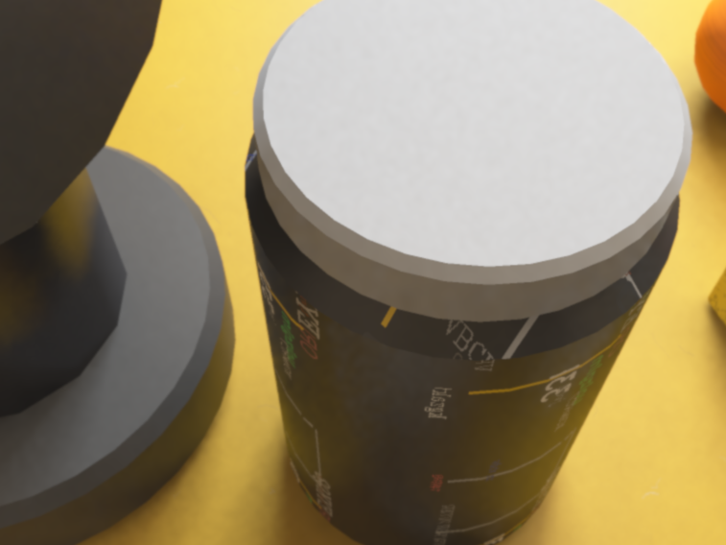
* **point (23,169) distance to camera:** 0.159 m
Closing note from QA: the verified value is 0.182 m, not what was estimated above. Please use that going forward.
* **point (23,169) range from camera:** 0.182 m
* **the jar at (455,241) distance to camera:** 0.154 m
